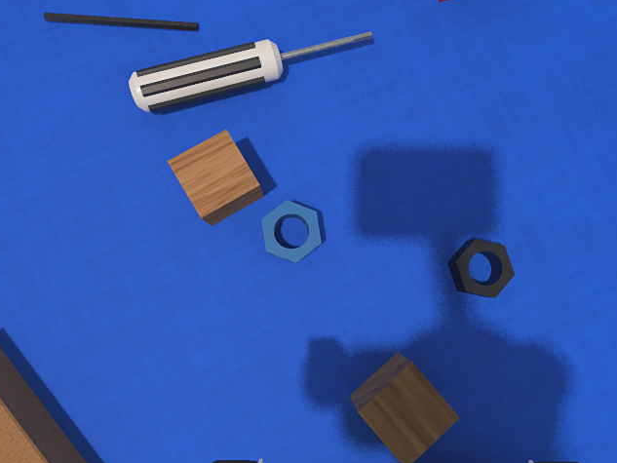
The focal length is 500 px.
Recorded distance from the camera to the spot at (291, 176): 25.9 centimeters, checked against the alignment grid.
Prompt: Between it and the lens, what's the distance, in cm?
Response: 25.9 cm

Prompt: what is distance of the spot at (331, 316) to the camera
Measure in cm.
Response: 25.2 cm

